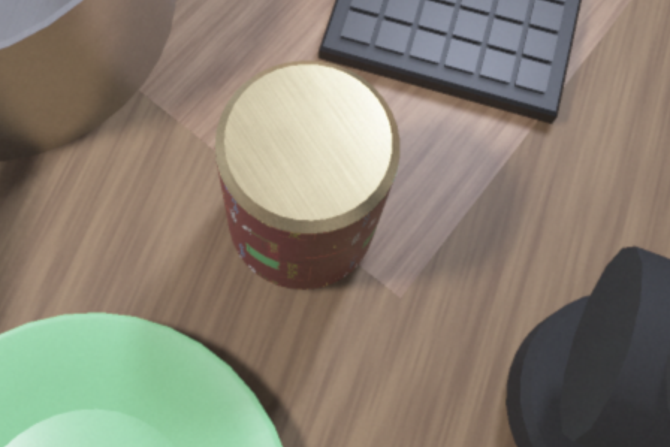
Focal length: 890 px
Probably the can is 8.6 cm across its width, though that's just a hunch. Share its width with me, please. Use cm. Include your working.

Distance from the camera ≈ 34.7 cm
Opposite edges: (216, 142), (384, 203)
Size in pixels = √((384 − 216)² + (203 − 142)²) = 179 px
Physical size = distance from the camera × size in pixels / focal length = 34.7 × 179 / 890 = 7.0 cm
